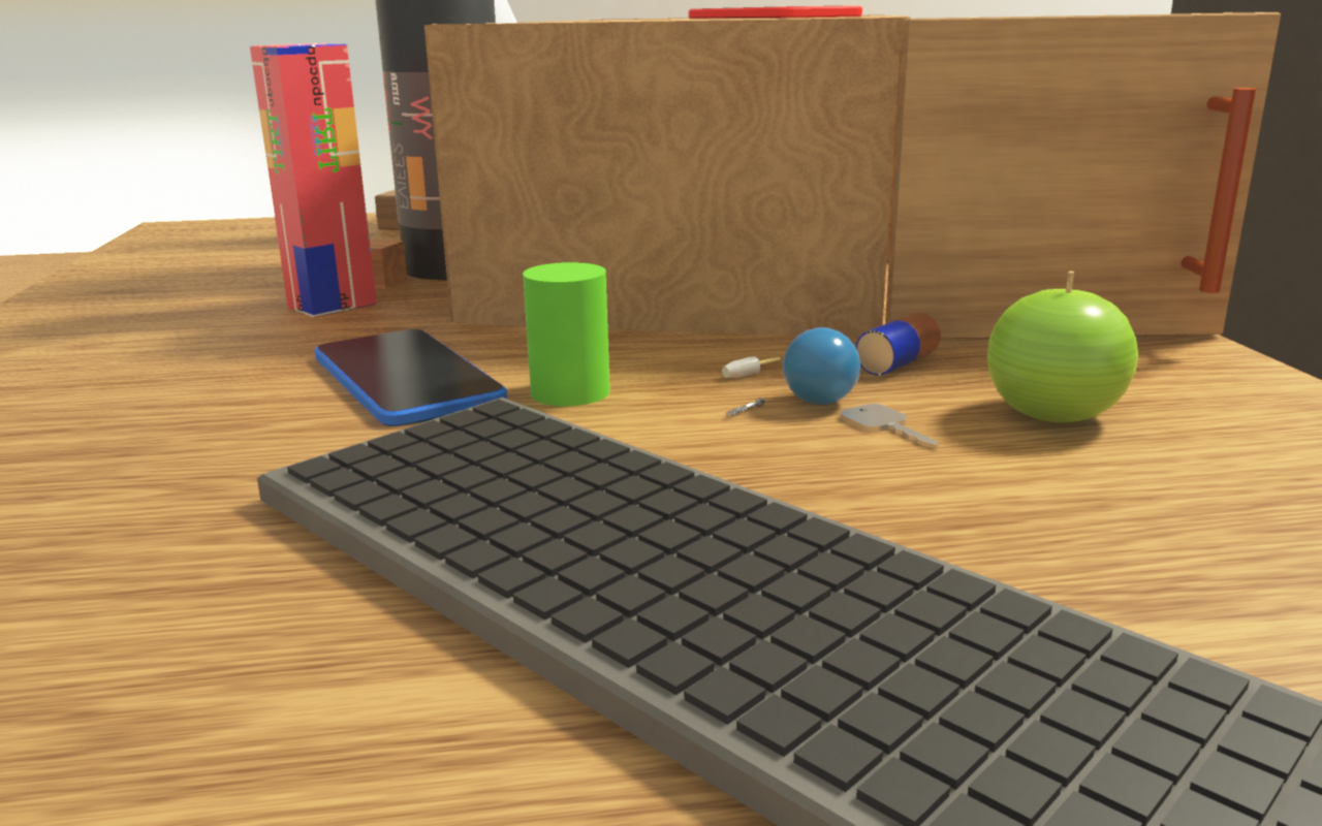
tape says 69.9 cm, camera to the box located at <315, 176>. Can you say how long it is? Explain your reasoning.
Distance ≈ 69.9 cm (given)
Endpoints: (298, 44), (329, 313)
Size in the image = √((329 - 298)² + (313 - 44)²) = 271 px
Focal length ≈ 1050 px
Real size = distance × size in the image / focal length = 69.9 × 271 / 1050 = 18.0 cm
